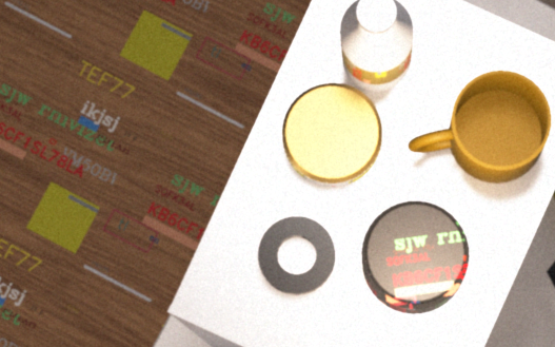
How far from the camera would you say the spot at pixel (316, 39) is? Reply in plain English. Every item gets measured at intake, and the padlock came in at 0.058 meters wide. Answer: 2.42 meters, roughly.
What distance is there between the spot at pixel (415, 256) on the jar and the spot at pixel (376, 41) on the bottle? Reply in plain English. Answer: The distance is about 0.18 meters.
